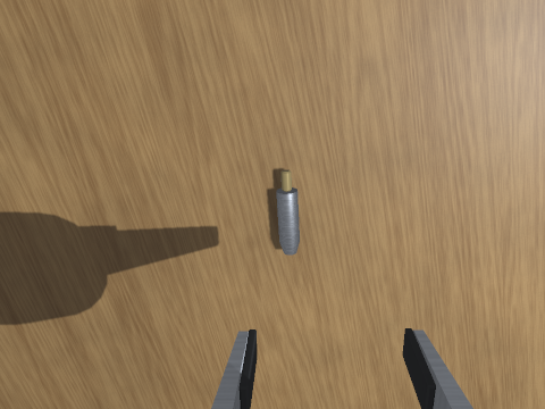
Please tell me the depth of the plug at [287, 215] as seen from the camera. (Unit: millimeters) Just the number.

219

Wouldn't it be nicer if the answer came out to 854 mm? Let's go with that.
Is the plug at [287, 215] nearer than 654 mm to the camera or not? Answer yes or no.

yes

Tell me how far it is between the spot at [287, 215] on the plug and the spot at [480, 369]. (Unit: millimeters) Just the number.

164

